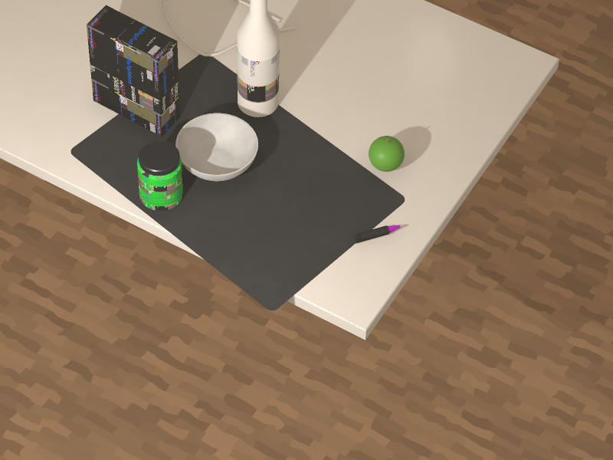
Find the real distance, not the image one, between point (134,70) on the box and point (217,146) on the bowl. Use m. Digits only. 0.21
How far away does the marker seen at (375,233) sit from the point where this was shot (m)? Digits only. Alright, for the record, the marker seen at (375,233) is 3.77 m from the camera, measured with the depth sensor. 3.77
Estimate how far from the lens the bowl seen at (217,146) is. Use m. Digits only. 3.91
